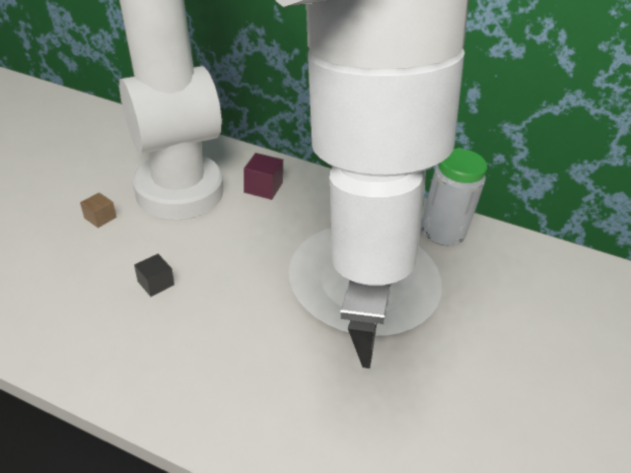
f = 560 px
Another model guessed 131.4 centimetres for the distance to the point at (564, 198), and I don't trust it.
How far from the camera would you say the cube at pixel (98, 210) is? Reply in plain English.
The depth is 73.3 centimetres.

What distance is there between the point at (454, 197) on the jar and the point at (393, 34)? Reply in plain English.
About 50.6 centimetres, straight-line.

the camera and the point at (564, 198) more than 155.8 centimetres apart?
No

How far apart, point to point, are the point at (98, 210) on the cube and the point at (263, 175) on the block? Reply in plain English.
They're about 22.5 centimetres apart.

